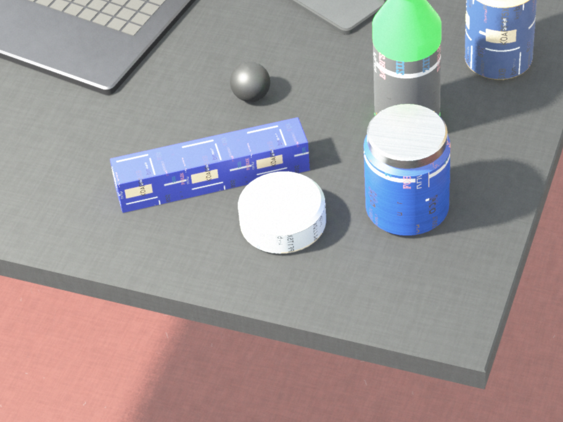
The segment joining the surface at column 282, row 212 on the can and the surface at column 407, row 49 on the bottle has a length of 0.2 metres.
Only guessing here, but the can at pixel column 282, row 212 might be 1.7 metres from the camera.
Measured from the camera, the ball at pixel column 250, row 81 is 1.7 metres away.
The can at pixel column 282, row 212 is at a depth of 1.6 metres.
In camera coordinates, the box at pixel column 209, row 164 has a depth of 1.6 metres.
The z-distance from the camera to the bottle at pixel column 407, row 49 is 1.6 metres.
